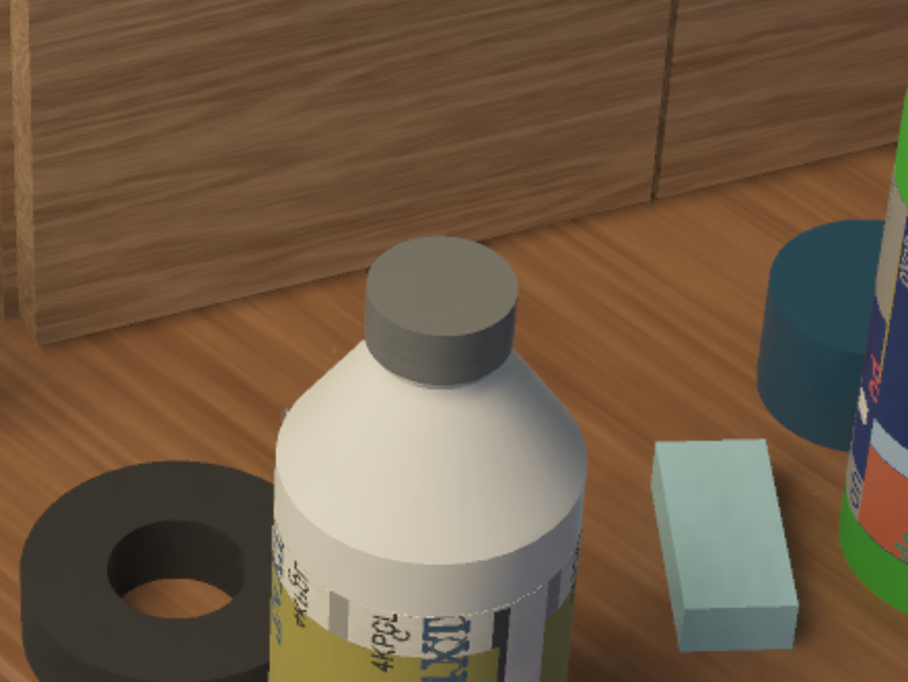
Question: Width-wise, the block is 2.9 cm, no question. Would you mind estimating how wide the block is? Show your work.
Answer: Actual size ≈ 2.9 cm, as given
No estimate is needed, so the answer is 2.9 cm.
